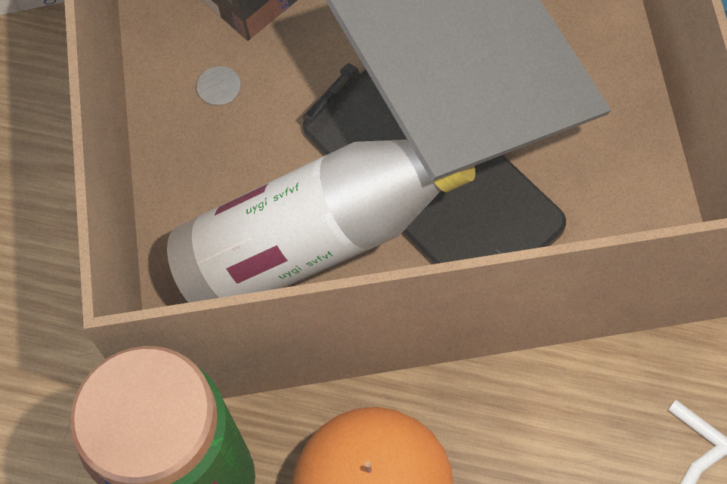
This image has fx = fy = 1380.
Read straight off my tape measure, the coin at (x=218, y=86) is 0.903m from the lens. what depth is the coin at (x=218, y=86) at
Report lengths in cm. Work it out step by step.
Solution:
Distance from the camera = 90.3 cm, as given
There's nothing to calculate: the depth is 90.3 cm.
